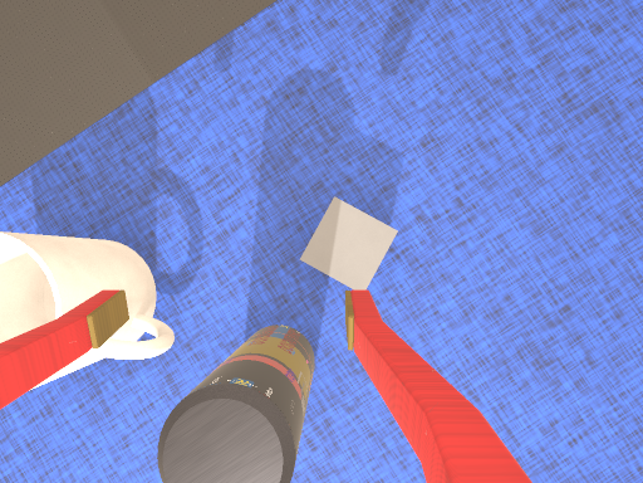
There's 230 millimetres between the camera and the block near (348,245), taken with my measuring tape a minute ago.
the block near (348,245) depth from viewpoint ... 230 millimetres
